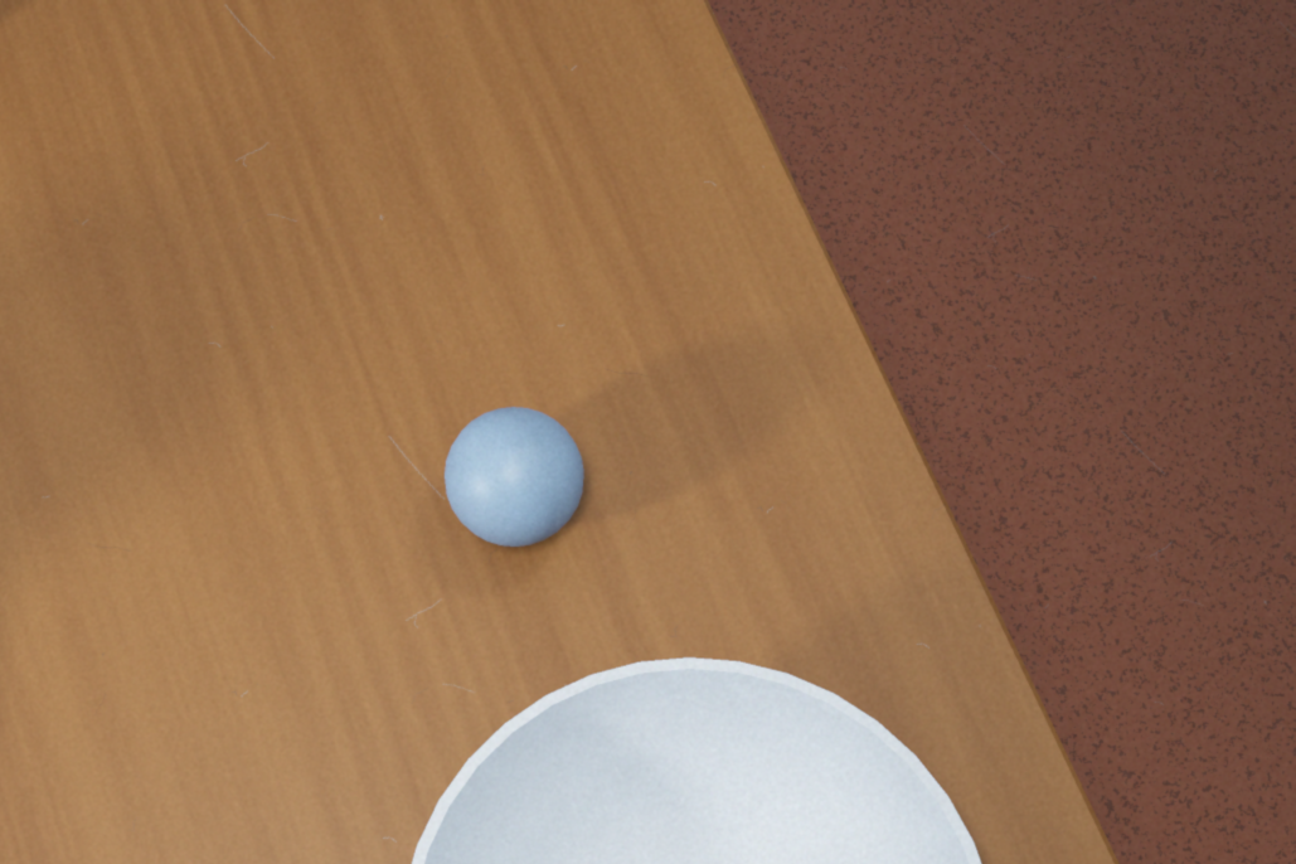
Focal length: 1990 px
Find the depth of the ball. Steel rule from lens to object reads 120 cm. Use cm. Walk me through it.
Distance = 120.0 cm (given)
So the depth is 120.0 cm.
